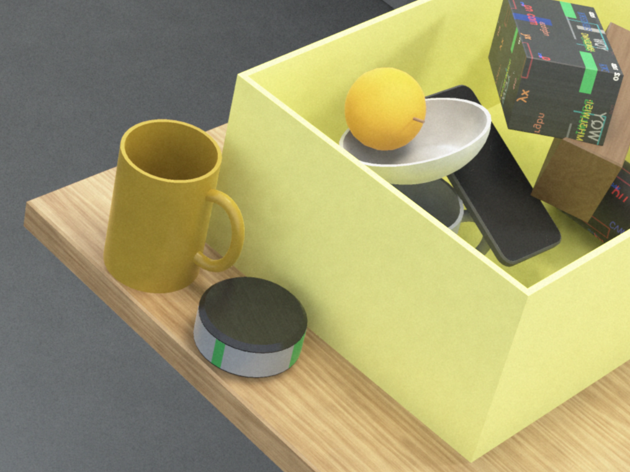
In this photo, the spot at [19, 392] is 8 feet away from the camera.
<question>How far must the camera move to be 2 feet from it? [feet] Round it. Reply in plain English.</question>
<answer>Going by the figure you gave, it's 6 feet.</answer>
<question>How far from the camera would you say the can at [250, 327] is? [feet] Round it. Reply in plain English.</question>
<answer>The camera is 5 feet from the can at [250, 327].</answer>
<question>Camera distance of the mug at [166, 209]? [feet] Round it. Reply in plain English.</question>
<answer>The camera is 5 feet from the mug at [166, 209].</answer>
